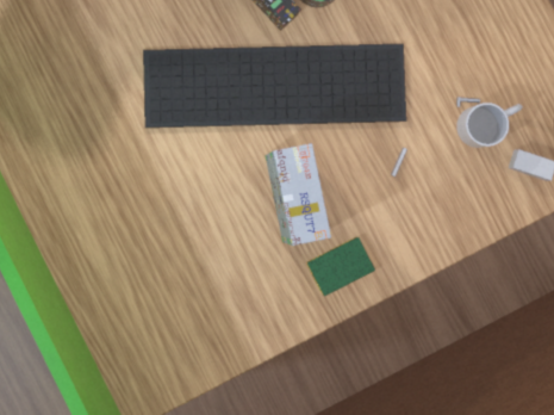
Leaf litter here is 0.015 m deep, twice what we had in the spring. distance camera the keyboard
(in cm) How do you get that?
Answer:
Real size ≈ 43.1 cm
Edge pixels: (145, 88), (404, 82)
Size in pixels = √((404 - 145)² + (88 - 82)²) = 259 px
Focal length ≈ 1610 px
Depth = focal length × real size / size in pixels = 1610 × 43.1 / 259 = 267.9 cm
